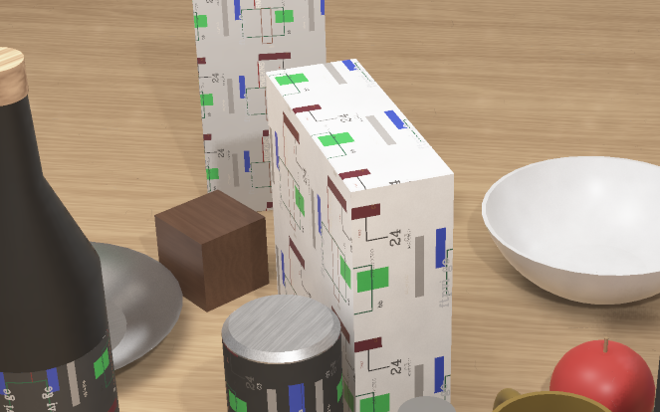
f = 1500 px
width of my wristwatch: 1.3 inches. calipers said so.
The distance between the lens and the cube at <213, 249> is 41.3 inches.
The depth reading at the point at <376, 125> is 33.6 inches.
